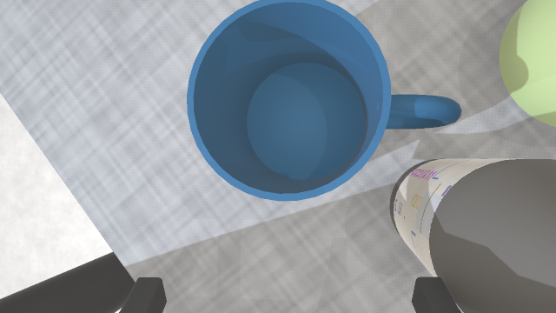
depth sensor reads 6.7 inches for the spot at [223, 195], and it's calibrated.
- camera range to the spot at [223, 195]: 6.7 inches
